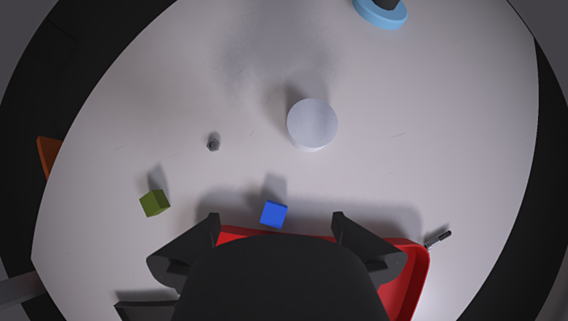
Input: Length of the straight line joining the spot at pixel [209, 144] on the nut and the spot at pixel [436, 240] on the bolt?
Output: 12 inches
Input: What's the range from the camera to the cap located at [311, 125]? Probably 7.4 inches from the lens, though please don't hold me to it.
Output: 7.5 inches
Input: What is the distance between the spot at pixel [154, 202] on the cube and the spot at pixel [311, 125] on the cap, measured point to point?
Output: 7.3 inches
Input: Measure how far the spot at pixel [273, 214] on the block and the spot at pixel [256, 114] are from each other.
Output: 4.3 inches
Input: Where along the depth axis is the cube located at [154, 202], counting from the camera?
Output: 7.6 inches
